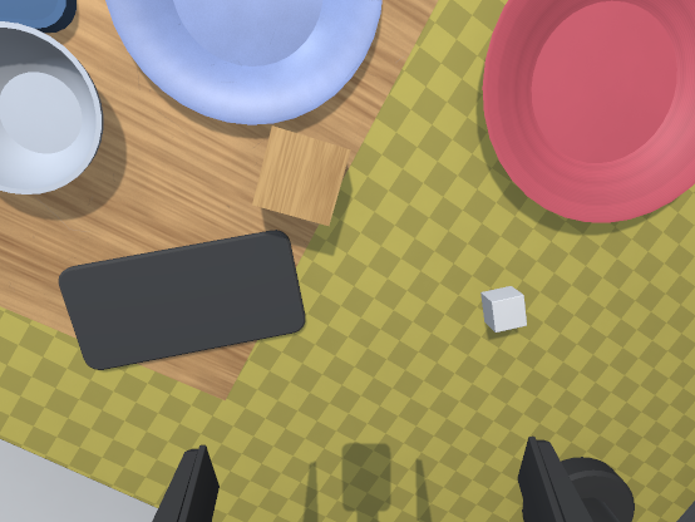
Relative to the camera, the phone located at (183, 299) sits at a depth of 35.4 cm.
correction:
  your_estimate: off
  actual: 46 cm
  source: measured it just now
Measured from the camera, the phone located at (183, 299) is 46 cm away.
